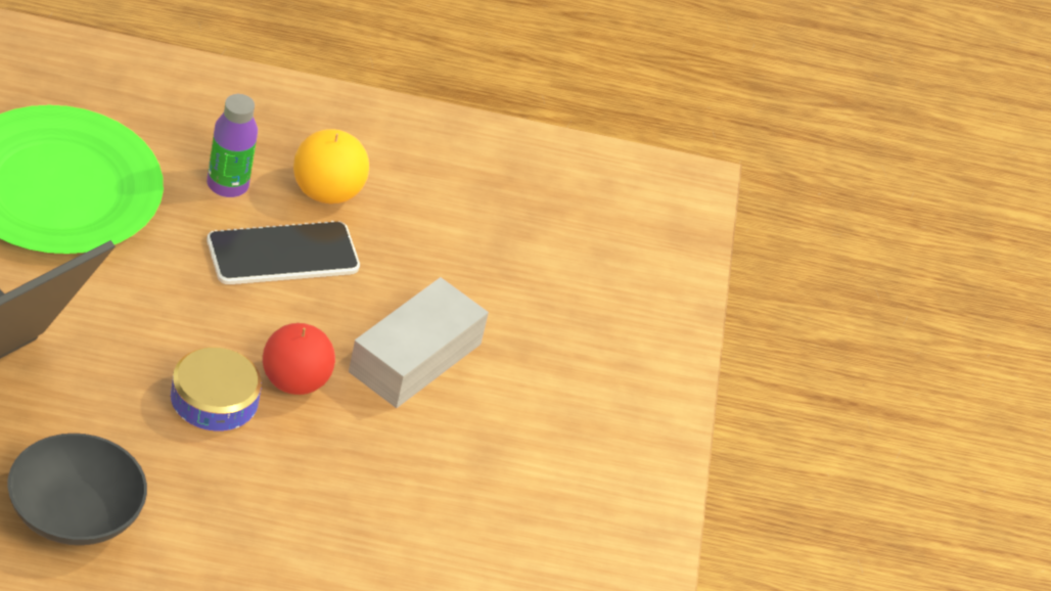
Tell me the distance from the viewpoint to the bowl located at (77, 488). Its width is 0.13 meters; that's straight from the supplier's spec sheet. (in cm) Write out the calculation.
Actual size = 13.0 cm, as given
Endpoints: (8, 489), (146, 489)
Apparent size = 146 - 8 = 138 px
Focal length ≈ 3320 px
Depth = focal length × actual size / apparent size = 3320 × 13.0 / 138 = 312.8 cm
